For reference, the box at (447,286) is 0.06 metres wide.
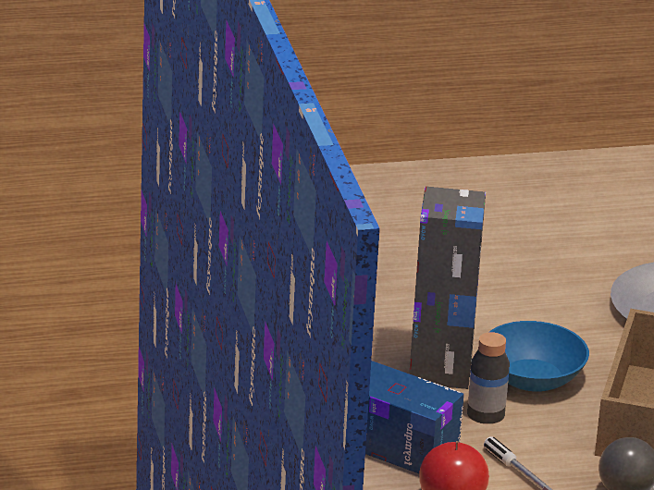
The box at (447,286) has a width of 0.06 metres.
